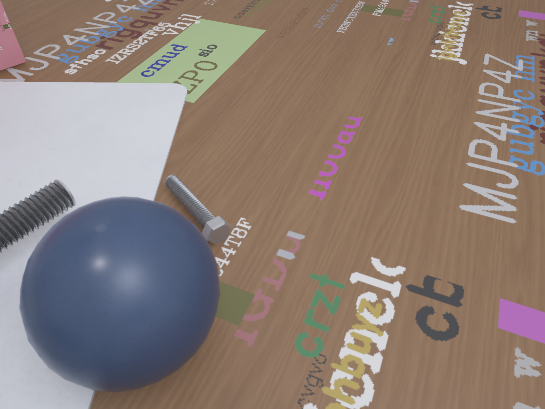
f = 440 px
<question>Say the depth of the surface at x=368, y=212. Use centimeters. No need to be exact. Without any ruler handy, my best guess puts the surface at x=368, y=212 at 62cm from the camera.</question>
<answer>23</answer>
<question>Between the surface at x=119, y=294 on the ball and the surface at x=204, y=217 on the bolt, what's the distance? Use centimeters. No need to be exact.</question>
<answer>9</answer>
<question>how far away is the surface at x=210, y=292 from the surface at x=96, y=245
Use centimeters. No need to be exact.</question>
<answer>4</answer>
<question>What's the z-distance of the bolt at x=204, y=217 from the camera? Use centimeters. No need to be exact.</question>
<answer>22</answer>
